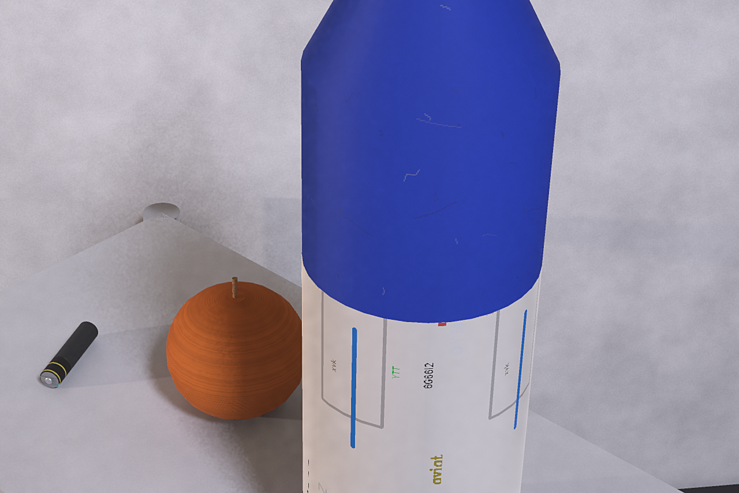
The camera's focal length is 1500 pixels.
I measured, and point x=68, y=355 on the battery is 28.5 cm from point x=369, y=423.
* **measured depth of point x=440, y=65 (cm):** 55.1
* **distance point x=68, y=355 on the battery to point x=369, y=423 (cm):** 28.5
